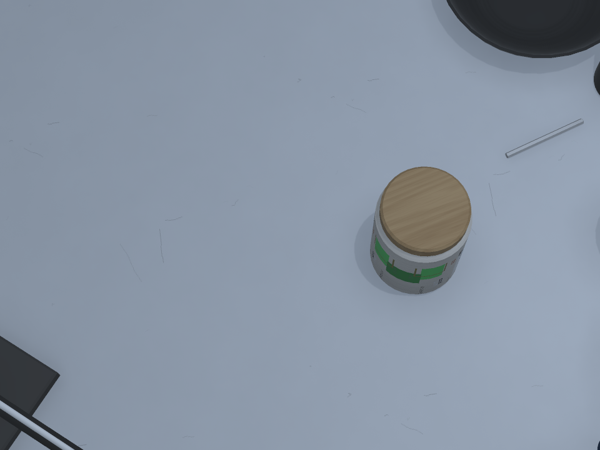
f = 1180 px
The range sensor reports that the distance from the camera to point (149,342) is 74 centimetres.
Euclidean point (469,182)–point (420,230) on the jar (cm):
11
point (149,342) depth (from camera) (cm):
74
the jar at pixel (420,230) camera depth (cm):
67
